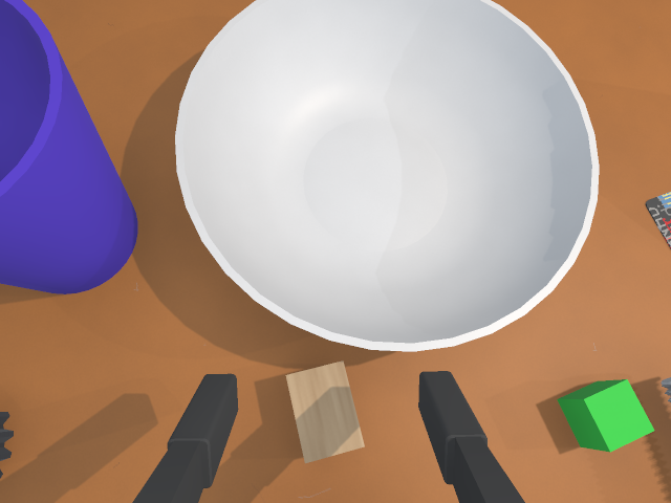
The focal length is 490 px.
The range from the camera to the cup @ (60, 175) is 137 mm.
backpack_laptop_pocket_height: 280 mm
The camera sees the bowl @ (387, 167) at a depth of 243 mm.
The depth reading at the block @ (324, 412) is 191 mm.
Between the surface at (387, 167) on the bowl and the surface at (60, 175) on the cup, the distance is 149 mm.
